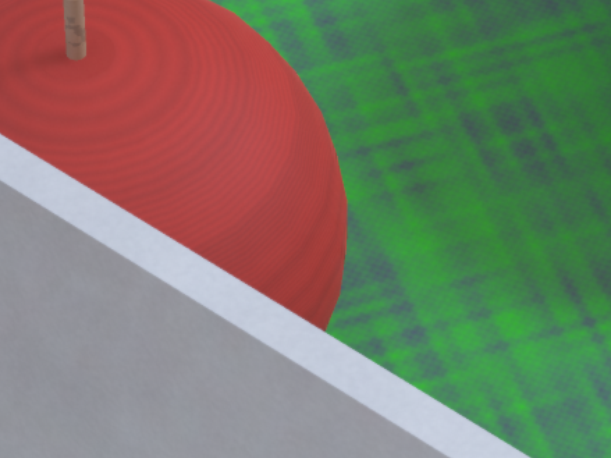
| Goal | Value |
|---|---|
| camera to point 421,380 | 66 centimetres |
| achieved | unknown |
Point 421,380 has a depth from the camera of 55.5 centimetres.
